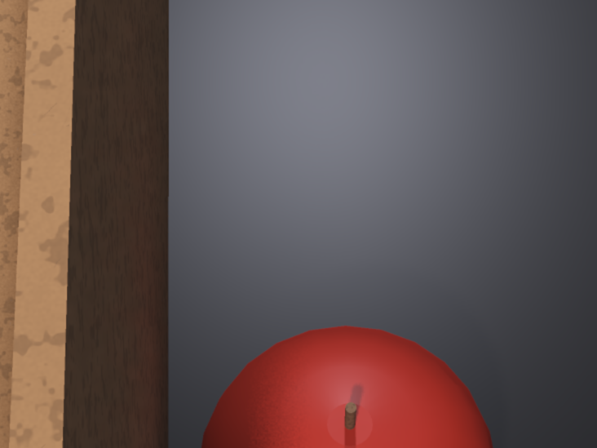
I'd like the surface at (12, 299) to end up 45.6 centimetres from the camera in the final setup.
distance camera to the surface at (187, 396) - 49.3 centimetres.
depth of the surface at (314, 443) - 41.7 centimetres.
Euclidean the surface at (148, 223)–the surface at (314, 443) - 6.6 centimetres.
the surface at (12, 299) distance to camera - 50.3 centimetres.
